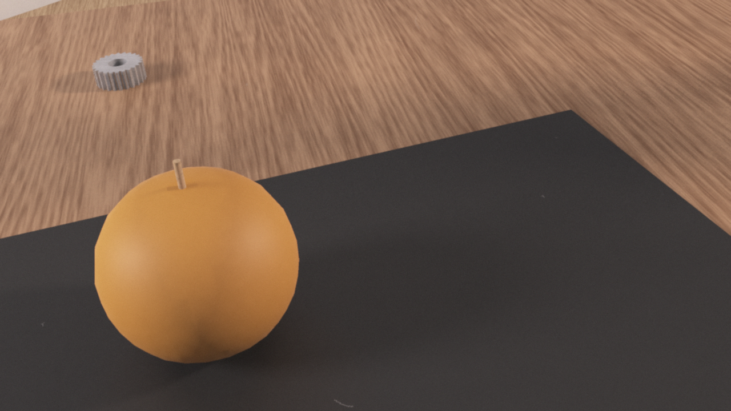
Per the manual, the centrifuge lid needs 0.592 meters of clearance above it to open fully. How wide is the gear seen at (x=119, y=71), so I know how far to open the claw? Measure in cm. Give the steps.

Depth: about 46.0 cm
Endpoints: (95, 77), (144, 66)
Size in pixels = sqrt((144 - 95)^2 + (77 - 66)^2) = 50 px
Focal length: about 760 px
Actual size = depth * size in pixels / focal length = 46.0 * 50 / 760 = 3.0 cm
